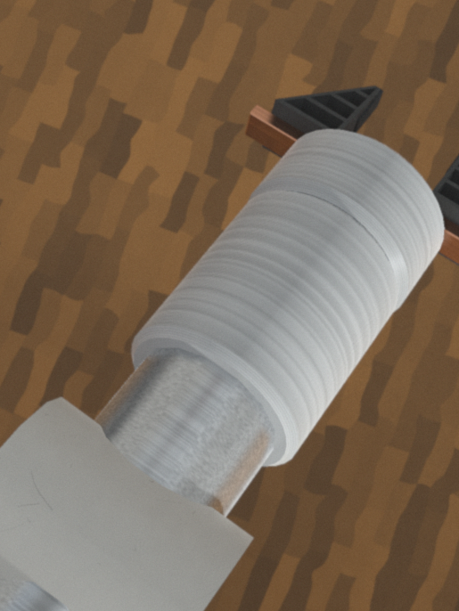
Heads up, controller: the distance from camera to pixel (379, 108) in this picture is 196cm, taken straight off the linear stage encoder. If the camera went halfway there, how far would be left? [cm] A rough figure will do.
98
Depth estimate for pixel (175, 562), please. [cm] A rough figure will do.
53
